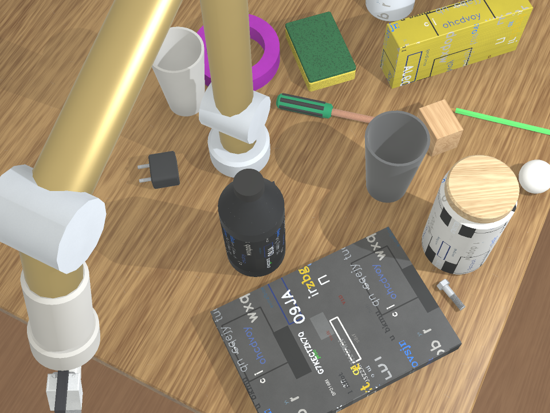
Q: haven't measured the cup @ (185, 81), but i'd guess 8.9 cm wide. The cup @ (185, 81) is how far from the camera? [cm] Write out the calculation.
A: Actual span ~ 5.9 cm
Endpoints: (154, 72), (204, 71)
Span in the image = sqrt((204 - 154)**2 + (72 - 71)**2) = 50 px
Focal length ~ 750 px
Distance = focal length * actual span / span in the image = 750 * 5.9 / 50 = 88.5 cm
